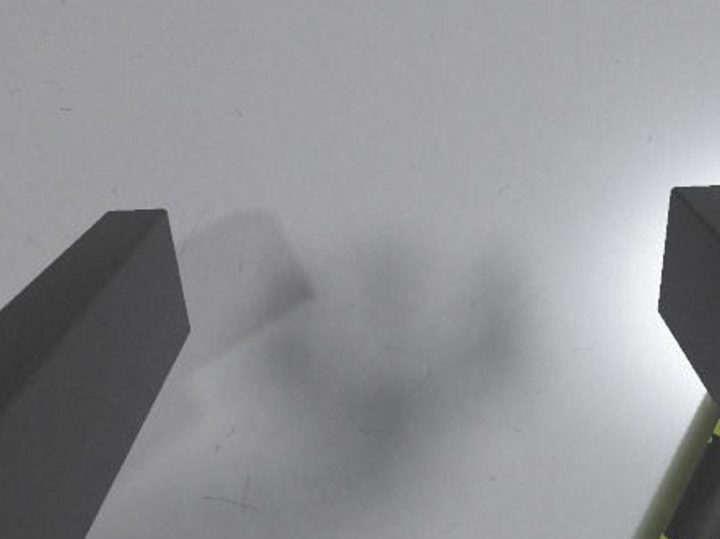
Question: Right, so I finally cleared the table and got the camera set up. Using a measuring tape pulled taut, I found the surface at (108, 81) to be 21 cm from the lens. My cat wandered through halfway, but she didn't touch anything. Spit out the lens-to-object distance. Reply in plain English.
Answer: The depth is 21 cm.

